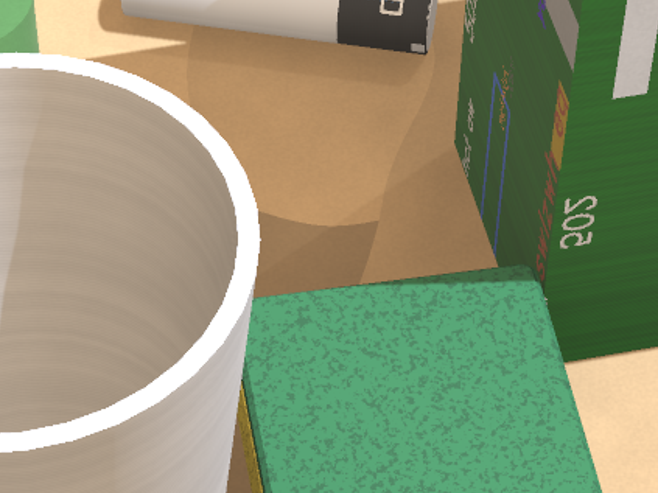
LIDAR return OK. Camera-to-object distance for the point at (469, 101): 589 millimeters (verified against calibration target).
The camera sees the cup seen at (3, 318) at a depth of 479 millimeters.
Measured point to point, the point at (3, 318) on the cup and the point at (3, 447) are 99 millimeters apart.
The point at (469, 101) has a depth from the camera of 589 millimeters.
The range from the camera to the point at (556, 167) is 519 millimeters.
